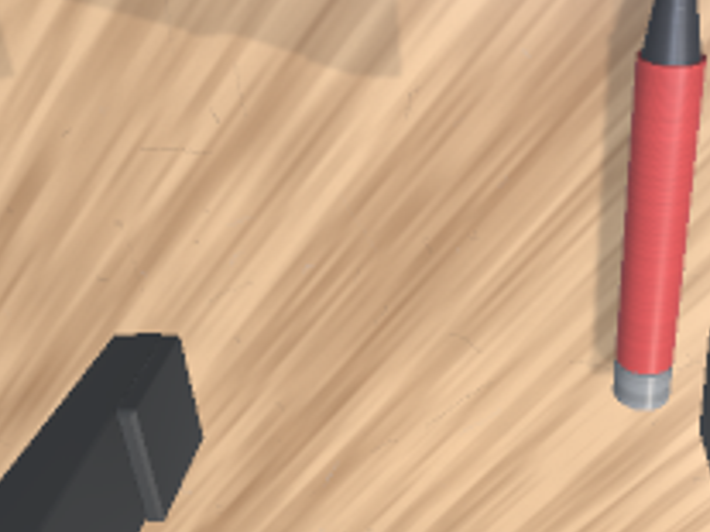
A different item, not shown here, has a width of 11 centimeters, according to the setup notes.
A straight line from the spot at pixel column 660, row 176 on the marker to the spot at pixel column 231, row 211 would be 11 centimeters long.
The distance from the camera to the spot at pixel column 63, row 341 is 26 centimeters.
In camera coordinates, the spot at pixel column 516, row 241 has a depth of 22 centimeters.
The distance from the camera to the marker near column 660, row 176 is 19 centimeters.
